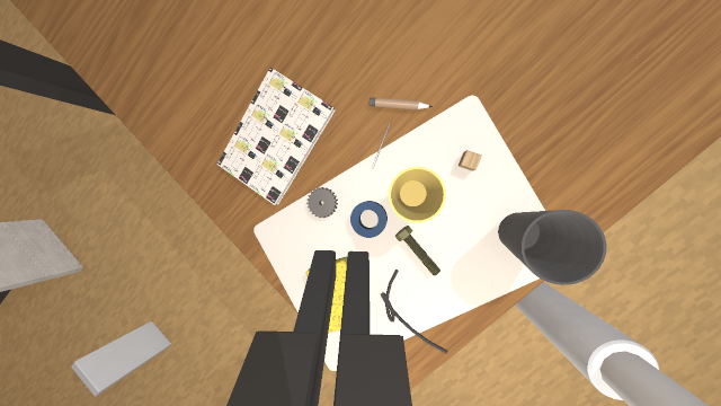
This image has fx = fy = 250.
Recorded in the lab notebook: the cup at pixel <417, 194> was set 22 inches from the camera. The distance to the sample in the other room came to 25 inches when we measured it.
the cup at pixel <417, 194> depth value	22 inches
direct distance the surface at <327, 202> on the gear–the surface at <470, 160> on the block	13 inches
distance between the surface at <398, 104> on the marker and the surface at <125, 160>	104 inches
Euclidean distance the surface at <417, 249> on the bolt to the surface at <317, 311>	17 inches
